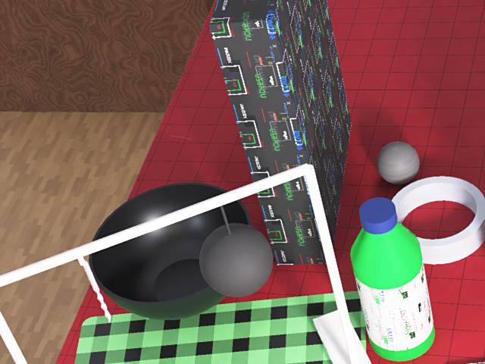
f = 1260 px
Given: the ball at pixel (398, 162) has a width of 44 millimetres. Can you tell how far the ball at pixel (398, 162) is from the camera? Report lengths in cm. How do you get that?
Real span = 4.4 cm (your figure)
Opposite edges: (377, 163), (419, 163)
Span in the image = 419 - 377 = 42 px
Distance = focal length * real span / span in the image = 1260 * 4.4 / 42 = 132.0 cm
